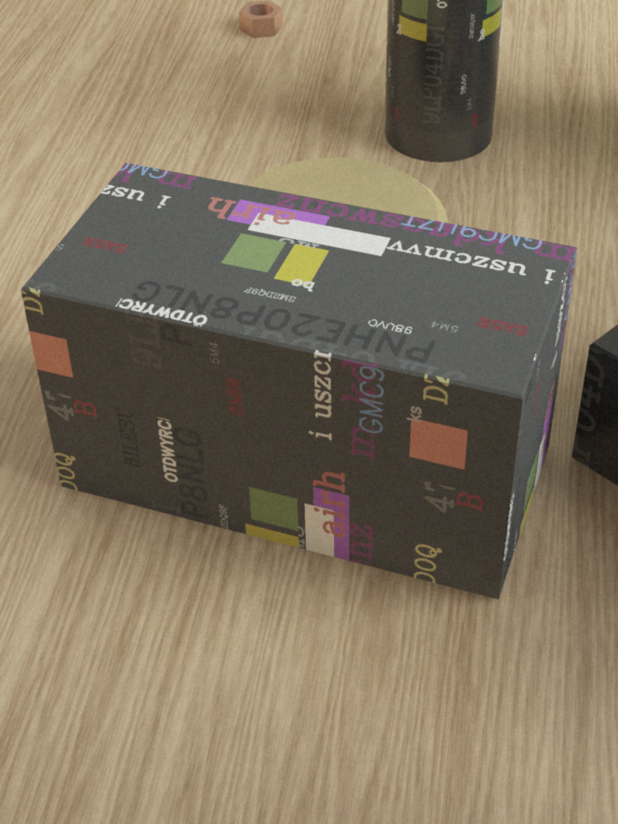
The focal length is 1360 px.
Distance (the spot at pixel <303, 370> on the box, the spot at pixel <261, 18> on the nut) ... 13.7 inches.
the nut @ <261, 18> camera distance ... 26.6 inches.
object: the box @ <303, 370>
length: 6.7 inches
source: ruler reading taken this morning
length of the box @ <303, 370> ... 6.7 inches.
